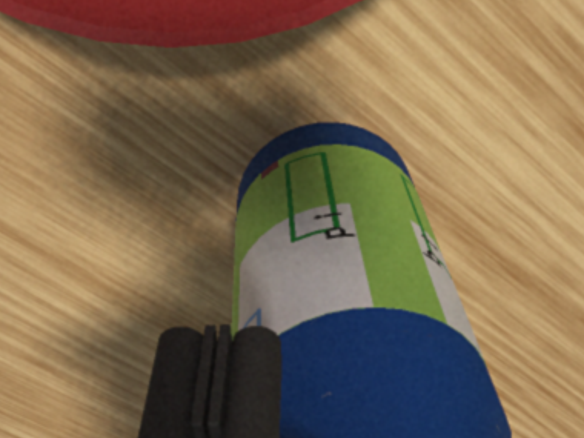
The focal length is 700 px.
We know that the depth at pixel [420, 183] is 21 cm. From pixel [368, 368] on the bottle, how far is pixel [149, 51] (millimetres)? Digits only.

110

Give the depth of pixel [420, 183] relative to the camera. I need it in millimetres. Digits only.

210

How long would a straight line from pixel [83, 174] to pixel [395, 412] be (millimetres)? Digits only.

127

